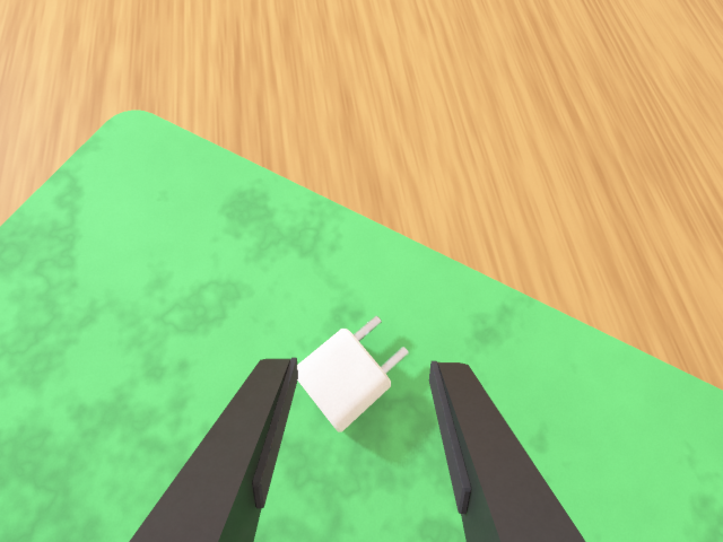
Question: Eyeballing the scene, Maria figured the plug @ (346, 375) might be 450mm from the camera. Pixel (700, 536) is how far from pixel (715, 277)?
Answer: About 136mm

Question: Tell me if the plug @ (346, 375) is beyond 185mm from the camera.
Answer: No

